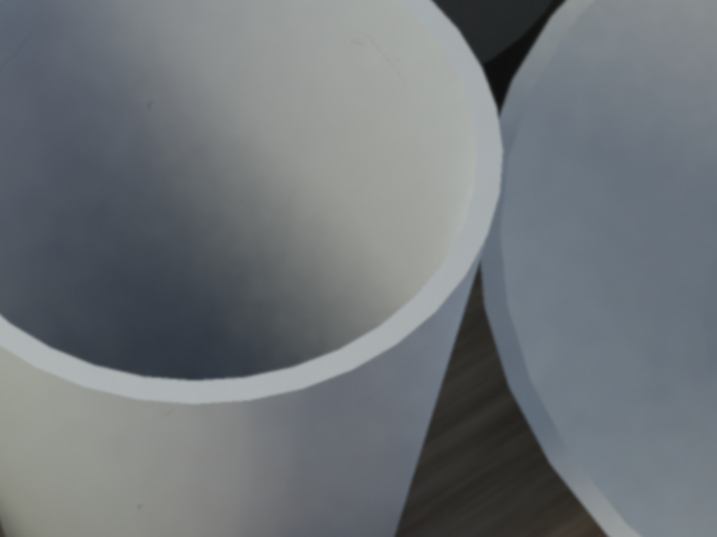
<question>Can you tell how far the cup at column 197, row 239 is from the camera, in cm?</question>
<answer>51.6</answer>
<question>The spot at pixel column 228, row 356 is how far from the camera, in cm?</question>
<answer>53.3</answer>
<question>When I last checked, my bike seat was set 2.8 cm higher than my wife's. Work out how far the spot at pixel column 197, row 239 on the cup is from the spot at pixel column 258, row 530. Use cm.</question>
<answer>5.9</answer>
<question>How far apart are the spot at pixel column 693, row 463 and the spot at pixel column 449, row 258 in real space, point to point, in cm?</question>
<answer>9</answer>
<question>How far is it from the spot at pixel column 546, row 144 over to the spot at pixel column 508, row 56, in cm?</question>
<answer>2</answer>
